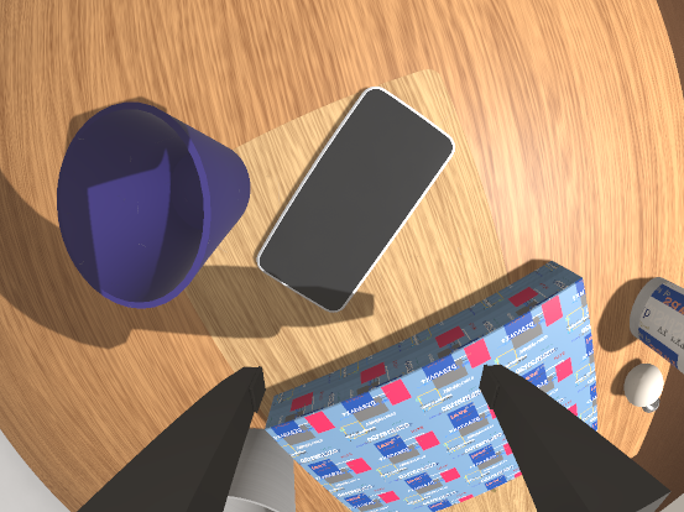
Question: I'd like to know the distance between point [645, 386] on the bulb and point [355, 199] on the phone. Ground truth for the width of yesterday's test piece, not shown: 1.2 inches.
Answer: That's roughly 13.6 inches.

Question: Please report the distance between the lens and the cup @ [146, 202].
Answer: 7.2 inches or so.

